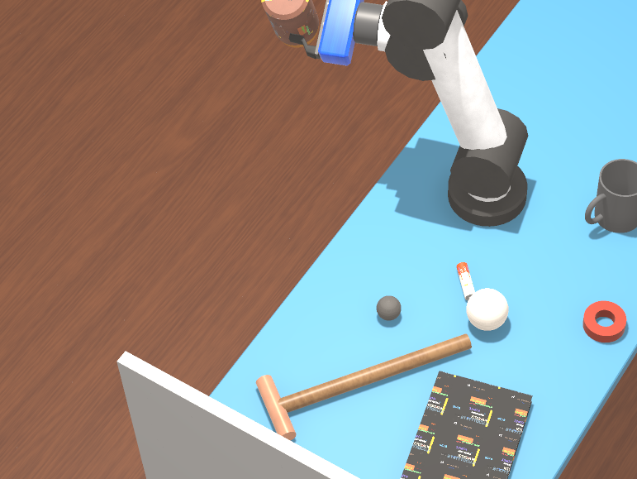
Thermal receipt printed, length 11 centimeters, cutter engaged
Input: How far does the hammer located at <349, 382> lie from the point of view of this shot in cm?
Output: 265
